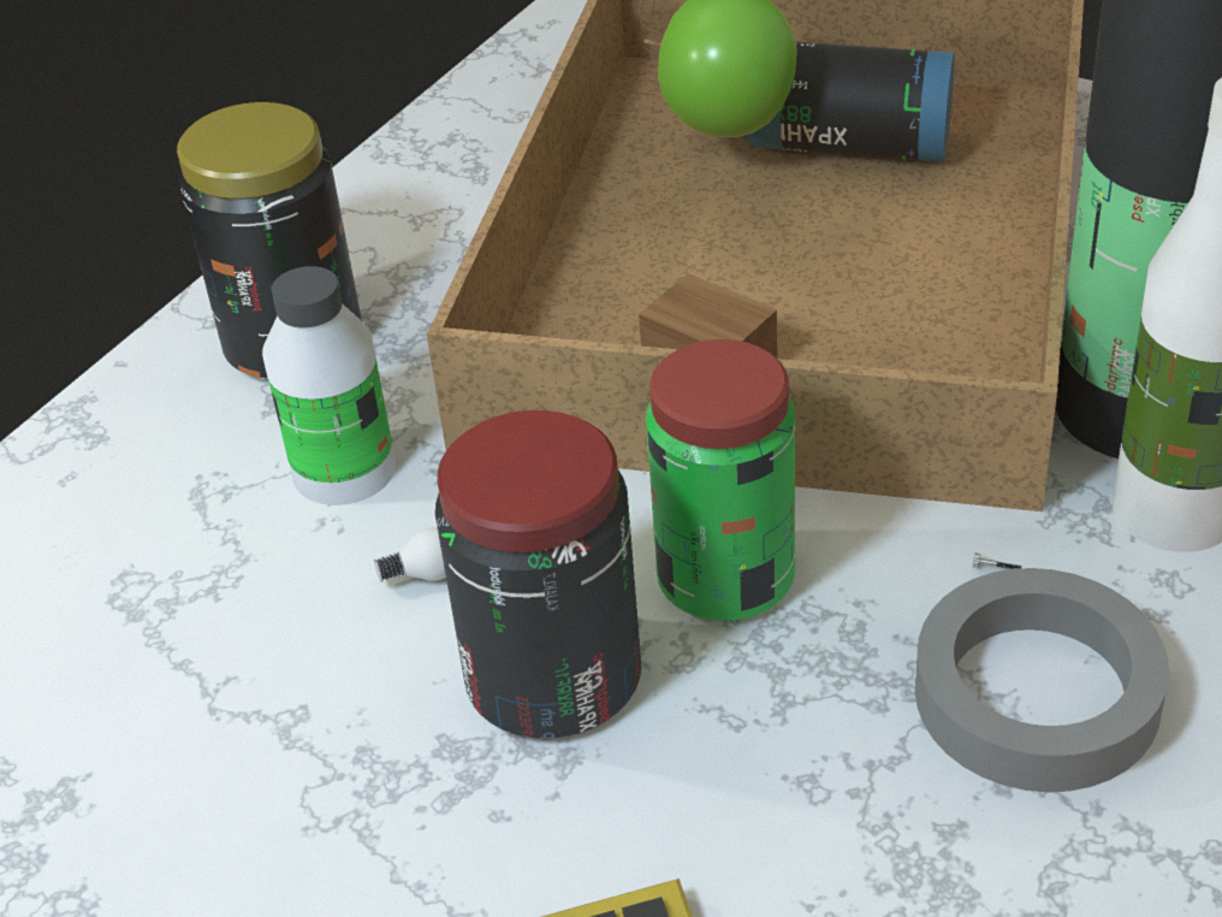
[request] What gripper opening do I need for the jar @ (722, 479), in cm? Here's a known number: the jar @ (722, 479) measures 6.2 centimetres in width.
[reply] 6.2
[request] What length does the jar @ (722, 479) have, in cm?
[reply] 12.8
